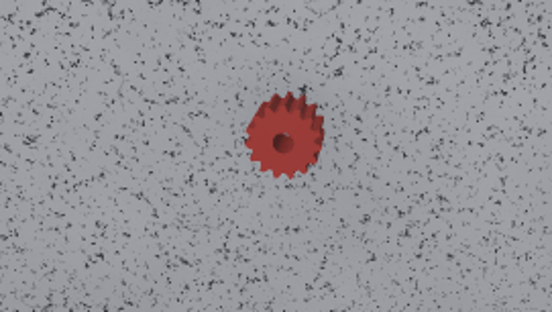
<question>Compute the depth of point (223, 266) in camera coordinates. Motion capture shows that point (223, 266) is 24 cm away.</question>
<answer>The stated value is 24 cm.</answer>
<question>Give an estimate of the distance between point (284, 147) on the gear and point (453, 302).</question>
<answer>I get 8.5 cm.</answer>
